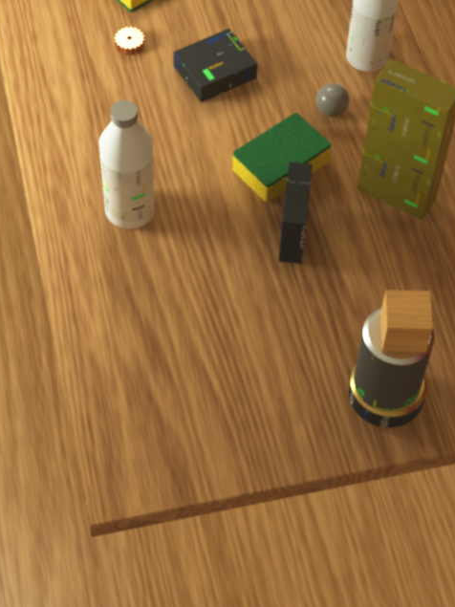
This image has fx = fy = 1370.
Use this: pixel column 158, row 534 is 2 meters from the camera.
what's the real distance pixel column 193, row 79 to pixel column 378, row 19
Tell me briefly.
The Euclidean distance from pixel column 193, row 79 to pixel column 378, row 19 measures 0.21 meters.

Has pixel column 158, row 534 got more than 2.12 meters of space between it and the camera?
nope

